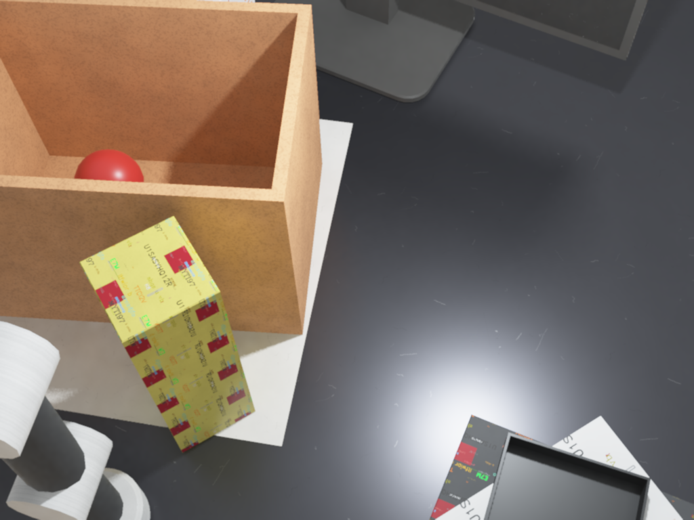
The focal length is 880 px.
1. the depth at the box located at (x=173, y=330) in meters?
0.604 metres
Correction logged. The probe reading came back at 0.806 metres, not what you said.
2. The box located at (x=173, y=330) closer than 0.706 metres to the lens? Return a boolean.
false
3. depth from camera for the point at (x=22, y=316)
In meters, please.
1.123 metres
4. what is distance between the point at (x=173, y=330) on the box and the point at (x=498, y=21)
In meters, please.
0.818 metres
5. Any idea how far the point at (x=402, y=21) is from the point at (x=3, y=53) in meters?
0.59 metres
